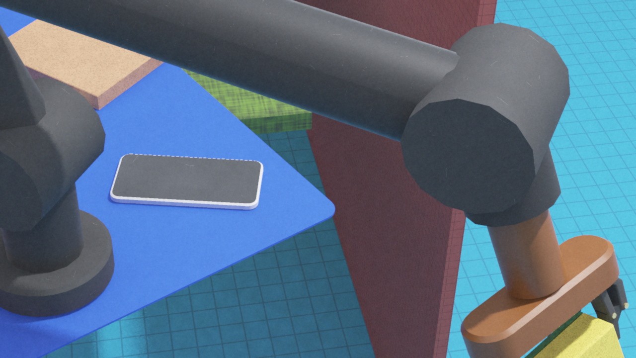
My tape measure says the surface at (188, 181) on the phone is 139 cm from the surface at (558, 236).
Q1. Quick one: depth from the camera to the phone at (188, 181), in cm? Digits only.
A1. 130.6

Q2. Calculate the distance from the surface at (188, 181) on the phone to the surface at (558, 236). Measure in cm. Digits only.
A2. 139

